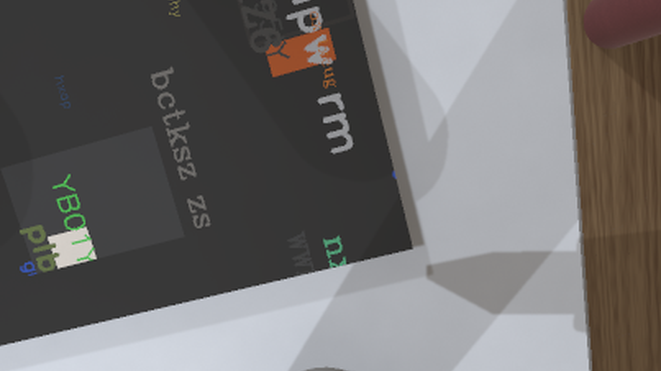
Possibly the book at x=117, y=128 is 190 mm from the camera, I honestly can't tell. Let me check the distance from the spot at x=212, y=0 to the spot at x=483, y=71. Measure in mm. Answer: 114
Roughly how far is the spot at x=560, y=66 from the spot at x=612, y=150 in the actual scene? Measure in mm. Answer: 808
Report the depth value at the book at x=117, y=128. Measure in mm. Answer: 243
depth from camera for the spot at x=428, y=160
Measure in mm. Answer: 248
